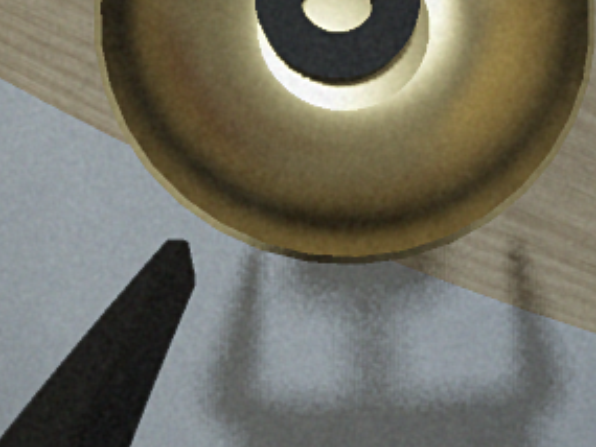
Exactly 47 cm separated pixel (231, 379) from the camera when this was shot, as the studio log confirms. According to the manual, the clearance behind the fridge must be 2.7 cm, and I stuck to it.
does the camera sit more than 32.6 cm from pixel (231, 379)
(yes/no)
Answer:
Yes
